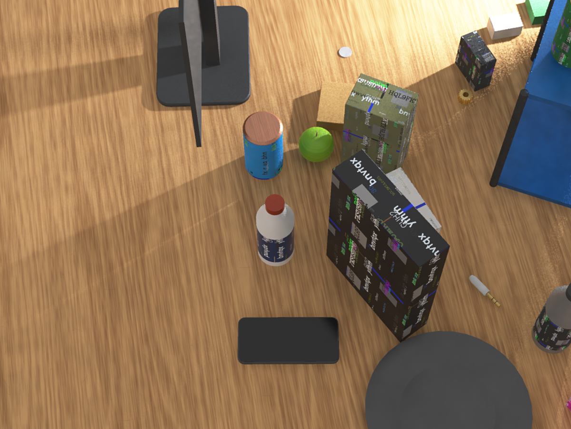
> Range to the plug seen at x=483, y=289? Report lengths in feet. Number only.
5.7
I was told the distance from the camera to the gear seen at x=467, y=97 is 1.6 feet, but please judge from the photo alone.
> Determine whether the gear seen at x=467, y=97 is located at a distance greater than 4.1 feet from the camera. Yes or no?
Yes
